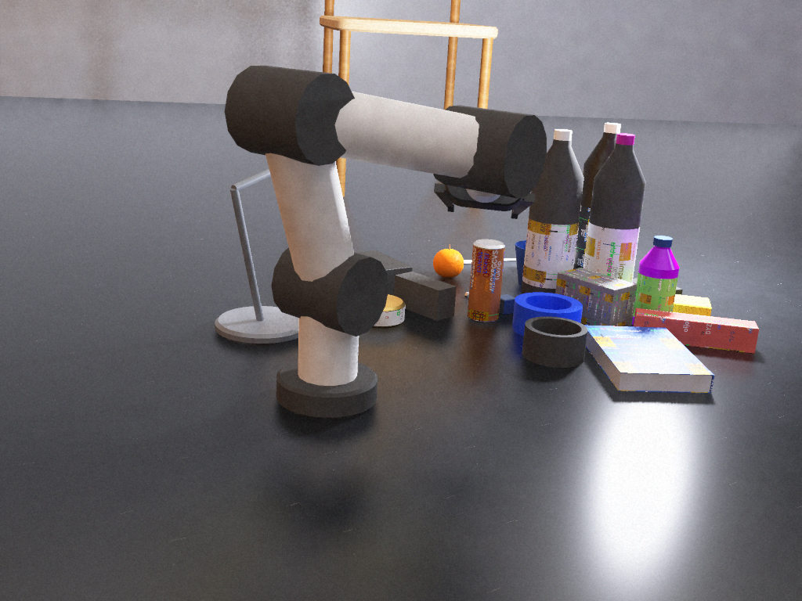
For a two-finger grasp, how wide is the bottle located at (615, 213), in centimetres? Around 9 centimetres
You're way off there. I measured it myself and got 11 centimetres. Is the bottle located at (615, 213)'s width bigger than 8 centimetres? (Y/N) Y
